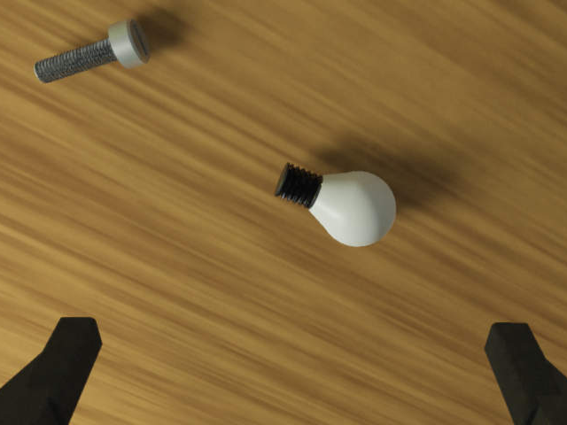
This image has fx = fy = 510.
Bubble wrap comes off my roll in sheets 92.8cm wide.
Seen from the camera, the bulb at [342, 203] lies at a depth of 17.6cm.
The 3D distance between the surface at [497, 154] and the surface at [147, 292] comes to 15.8cm.
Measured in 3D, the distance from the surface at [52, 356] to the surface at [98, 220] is 9.9cm.
